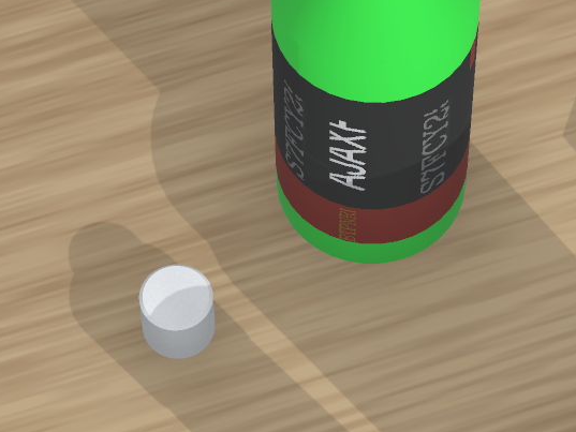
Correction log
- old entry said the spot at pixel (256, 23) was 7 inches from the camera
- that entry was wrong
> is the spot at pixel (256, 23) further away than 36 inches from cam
Yes
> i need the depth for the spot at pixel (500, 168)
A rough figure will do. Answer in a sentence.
In camera coordinates, the spot at pixel (500, 168) has a depth of 45 inches.
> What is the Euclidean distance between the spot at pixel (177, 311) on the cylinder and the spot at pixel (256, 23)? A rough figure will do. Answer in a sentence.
The vector from the spot at pixel (177, 311) on the cylinder to the spot at pixel (256, 23) has a length of 5 inches.
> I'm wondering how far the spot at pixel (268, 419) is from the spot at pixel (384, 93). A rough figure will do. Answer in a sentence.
As the crow flies, the spot at pixel (384, 93) to the spot at pixel (268, 419) is 5 inches.
